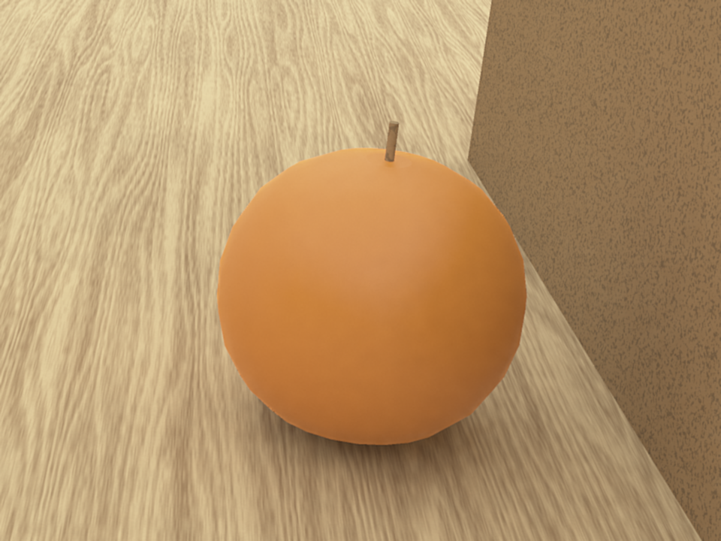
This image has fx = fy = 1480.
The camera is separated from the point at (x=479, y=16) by 94.4cm.
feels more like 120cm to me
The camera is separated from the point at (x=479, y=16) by 94.4cm.
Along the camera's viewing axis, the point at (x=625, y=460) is 40.8cm out.
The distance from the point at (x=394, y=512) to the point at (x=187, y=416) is 6.8cm.
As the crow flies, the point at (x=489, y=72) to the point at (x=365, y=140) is 7cm.
